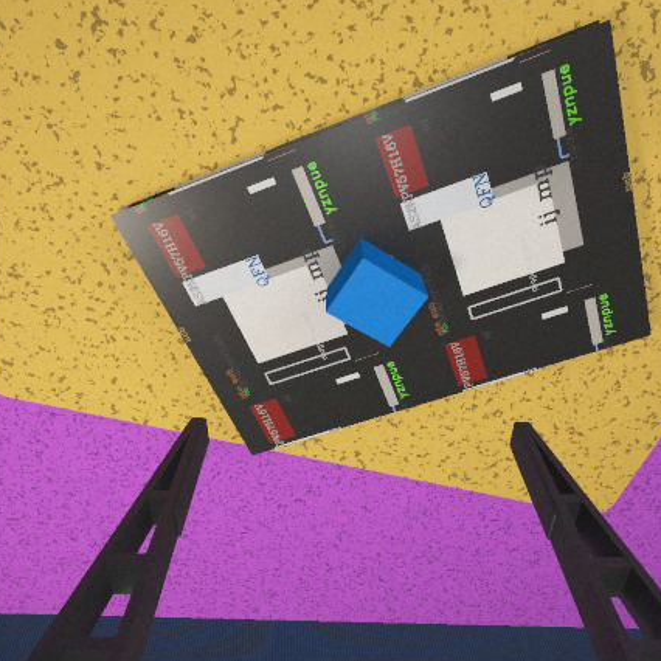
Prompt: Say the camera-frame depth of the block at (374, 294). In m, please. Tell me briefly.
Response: Estimated at 0.253 m.

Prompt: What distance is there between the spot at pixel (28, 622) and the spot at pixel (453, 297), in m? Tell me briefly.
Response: About 1.655 m apart.

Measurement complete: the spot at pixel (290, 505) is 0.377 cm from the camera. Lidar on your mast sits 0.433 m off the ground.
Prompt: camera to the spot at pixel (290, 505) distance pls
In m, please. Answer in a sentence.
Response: Roughly 0.377 m. The 0.377 cm figure must have the wrong number or unit.

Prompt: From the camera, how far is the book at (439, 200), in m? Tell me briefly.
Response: Looks like 0.257 m.

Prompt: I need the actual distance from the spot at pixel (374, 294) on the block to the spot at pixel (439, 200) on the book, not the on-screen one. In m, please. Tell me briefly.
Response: Close to 0.056 m.

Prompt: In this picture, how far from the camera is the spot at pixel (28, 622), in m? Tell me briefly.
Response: It's about 1.468 m away.

